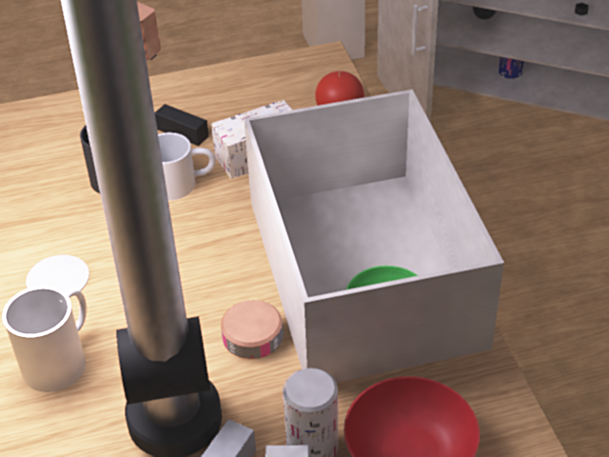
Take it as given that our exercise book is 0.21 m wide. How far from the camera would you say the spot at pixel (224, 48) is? The spot at pixel (224, 48) sits about 3.18 m away.
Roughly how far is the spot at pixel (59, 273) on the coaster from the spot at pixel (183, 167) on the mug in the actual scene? The distance is about 0.25 m.
